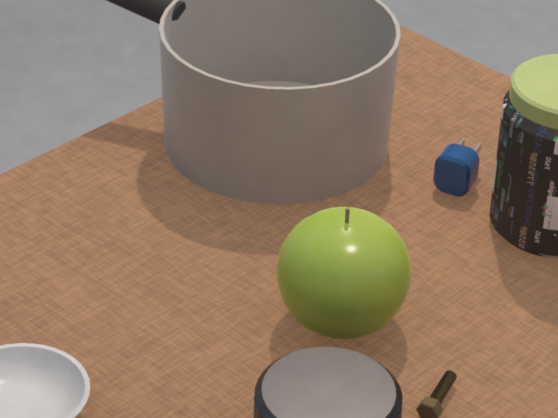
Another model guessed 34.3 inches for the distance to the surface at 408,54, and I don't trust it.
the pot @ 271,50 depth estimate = 50.8 inches
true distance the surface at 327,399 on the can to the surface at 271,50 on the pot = 16 inches
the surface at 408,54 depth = 53.2 inches
